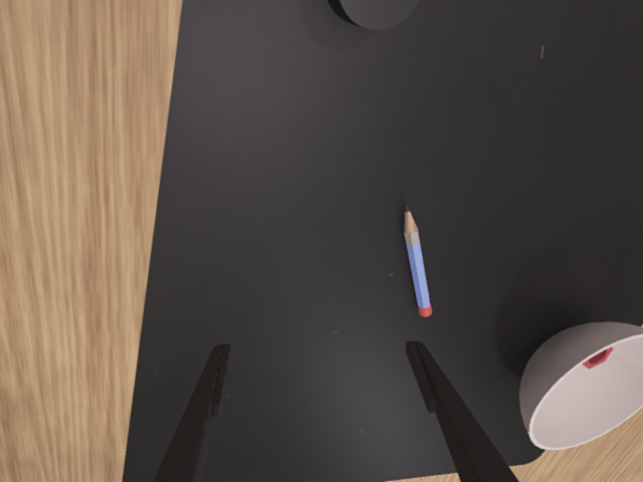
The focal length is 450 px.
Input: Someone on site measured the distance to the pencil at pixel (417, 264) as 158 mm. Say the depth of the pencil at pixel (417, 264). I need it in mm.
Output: 158 mm.
